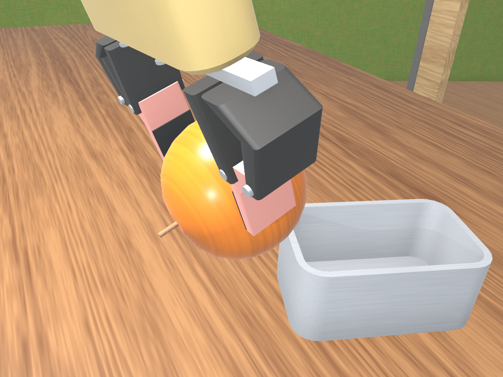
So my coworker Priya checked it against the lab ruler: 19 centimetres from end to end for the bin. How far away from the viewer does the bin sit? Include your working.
True span: about 19.0 cm (as stated)
Edges: (277, 273), (489, 265)
Span in the image = sqrt((489 - 277)^2 + (273 - 265)^2) = 212 px
Focal length: about 450 px
Depth = focal length * true span / span in the image = 450 * 19.0 / 212 = 40.3 cm
